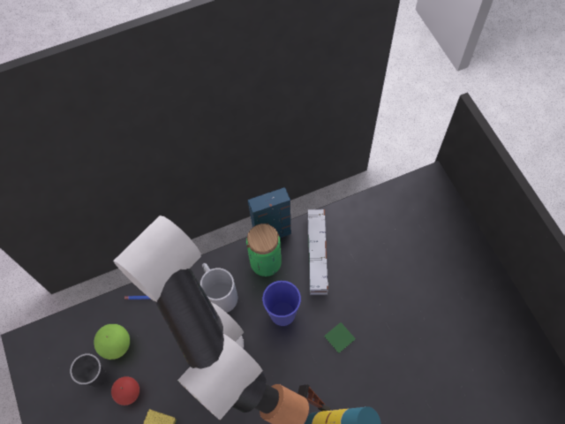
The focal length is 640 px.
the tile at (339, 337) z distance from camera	1.482 metres
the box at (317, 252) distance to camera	1.536 metres
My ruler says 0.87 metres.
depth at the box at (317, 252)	0.87 metres
